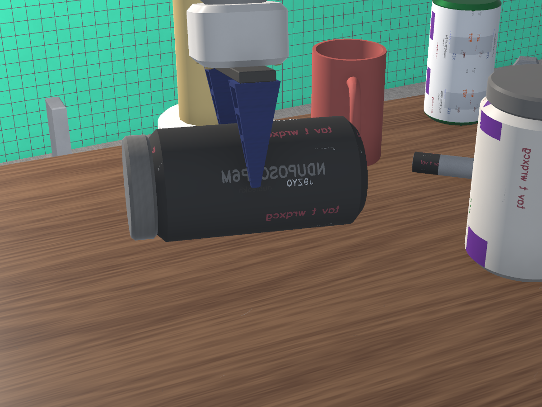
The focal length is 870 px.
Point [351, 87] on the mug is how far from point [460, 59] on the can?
16.8 centimeters

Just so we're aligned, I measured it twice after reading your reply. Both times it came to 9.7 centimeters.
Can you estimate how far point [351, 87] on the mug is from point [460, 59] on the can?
9.7 centimeters

